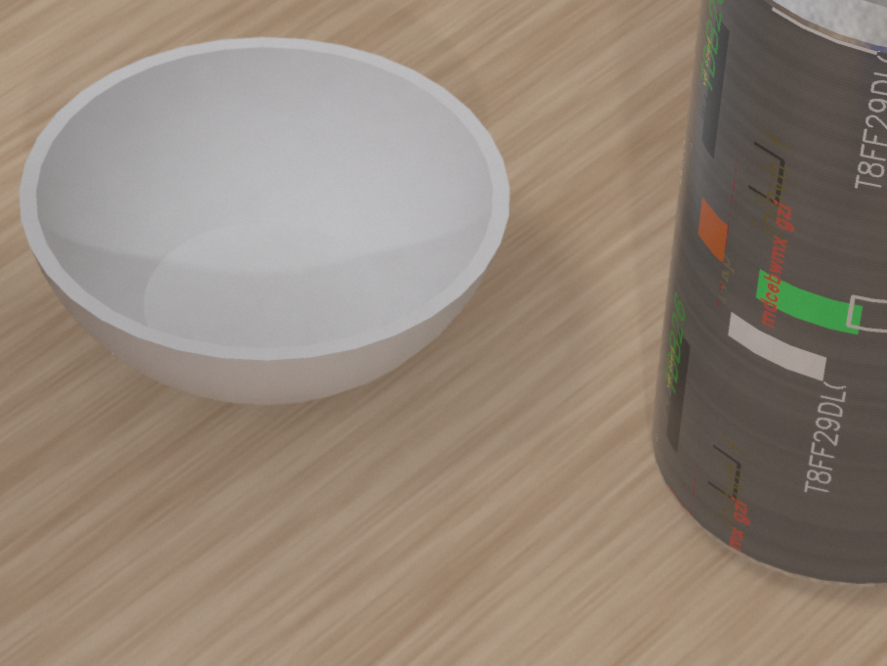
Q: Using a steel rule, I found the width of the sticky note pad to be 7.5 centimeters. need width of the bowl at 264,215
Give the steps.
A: Distance from the camera ≈ 55.8 cm
Edge pixels: (20, 210), (504, 232)
Size in pixels = √((504 - 20)² + (232 - 210)²) = 484 px
Focal length ≈ 3150 px
Real size = distance from the camera · size in pixels / focal length = 55.8 · 484 / 3150 = 8.6 cm
